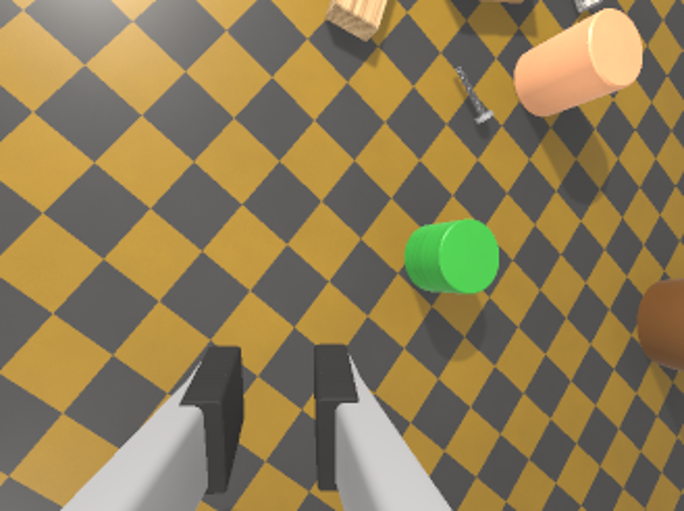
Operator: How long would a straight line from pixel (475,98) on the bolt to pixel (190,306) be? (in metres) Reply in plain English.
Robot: My estimate is 0.192 metres.
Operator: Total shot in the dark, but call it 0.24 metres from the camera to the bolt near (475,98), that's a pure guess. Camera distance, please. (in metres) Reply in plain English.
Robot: I'd say 0.257 metres.
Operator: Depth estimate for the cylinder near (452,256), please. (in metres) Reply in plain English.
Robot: 0.216 metres.
